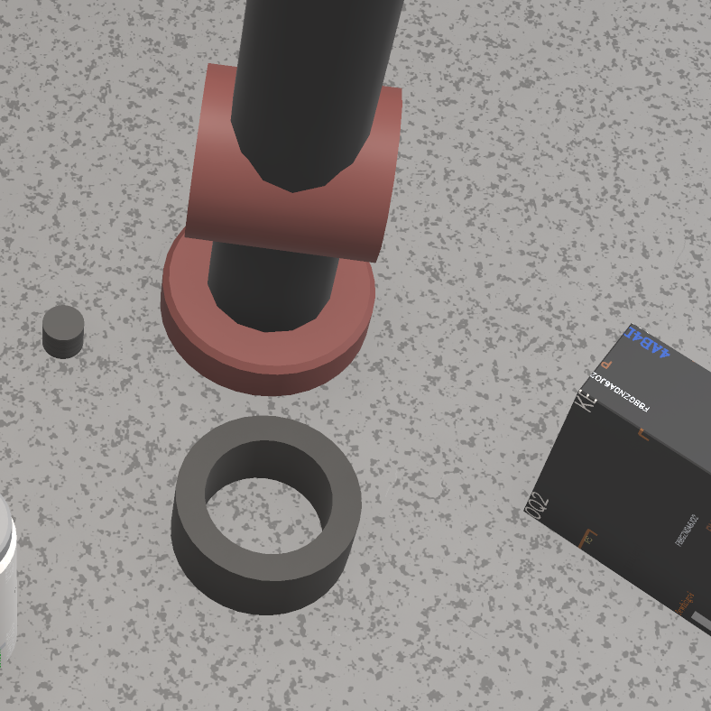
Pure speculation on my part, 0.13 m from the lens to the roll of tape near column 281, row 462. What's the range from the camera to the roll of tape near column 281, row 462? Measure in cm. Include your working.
True size ≈ 10.8 cm
Edges: (174, 497), (355, 533)
Apparent size = √((355 − 174)² + (533 − 497)²) = 185 px
Focal length ≈ 2020 px
Distance from the camera = focal length × true size / apparent size = 2020 × 10.8 / 185 = 117.9 cm
